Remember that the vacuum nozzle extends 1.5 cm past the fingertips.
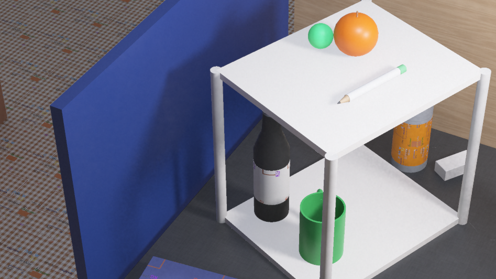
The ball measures 4 cm across.
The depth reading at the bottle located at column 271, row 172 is 185 cm.
